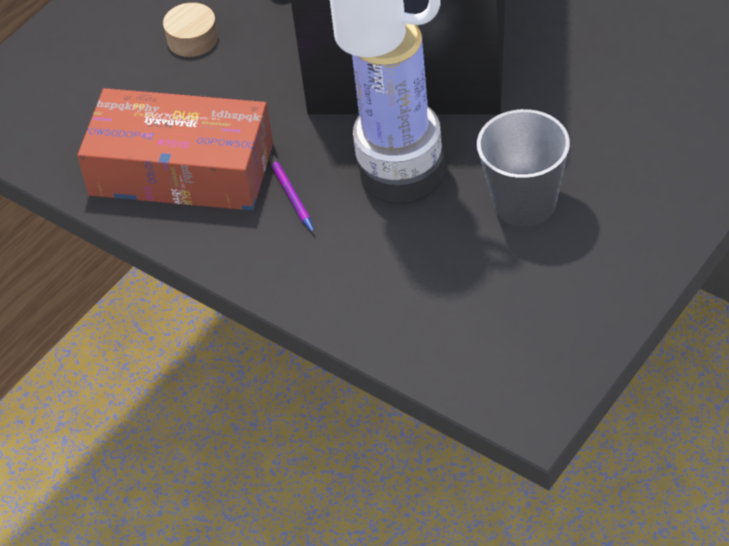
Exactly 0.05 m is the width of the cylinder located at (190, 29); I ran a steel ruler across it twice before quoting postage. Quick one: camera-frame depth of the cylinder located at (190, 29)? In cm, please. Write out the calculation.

Real size = 5.0 cm, as given
Opposite edges: (166, 34), (215, 24)
Apparent size = √((215 - 166)² + (34 - 24)²) = 50 px
Focal length ≈ 1960 px
Depth = focal length · real size / apparent size = 1960 · 5.0 / 50 = 196.0 cm
